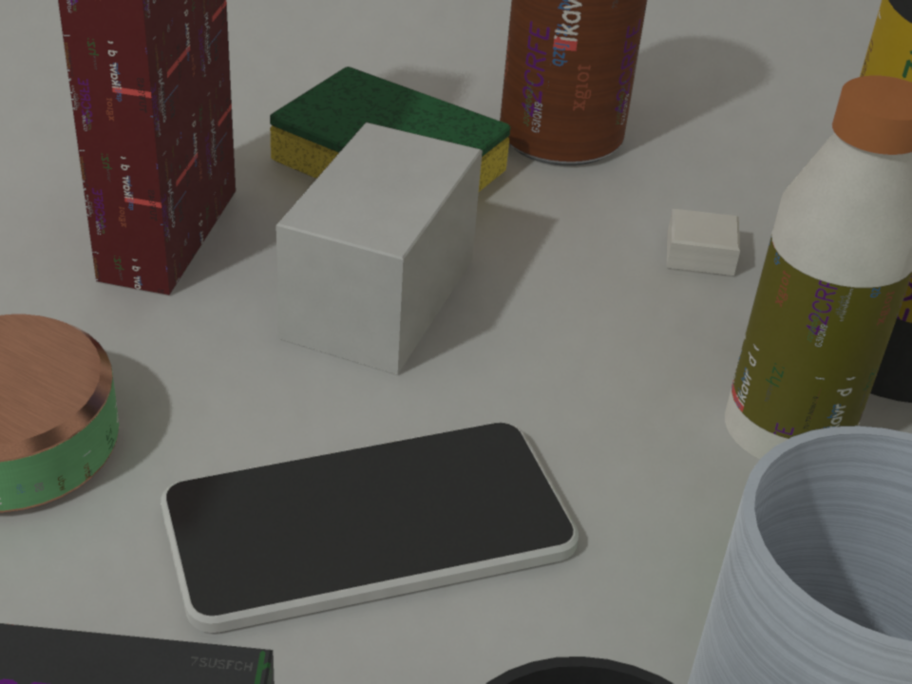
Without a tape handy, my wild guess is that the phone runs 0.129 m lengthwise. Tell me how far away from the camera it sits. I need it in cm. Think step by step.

True size ≈ 14.4 cm
Edge pixels: (174, 561), (551, 483)
Apparent size = sqrt((551 - 174)^2 + (561 - 483)^2) = 385 px
Focal length ≈ 1330 px
Distance from the camera = focal length * true size / apparent size = 1330 * 14.4 / 385 = 49.7 cm
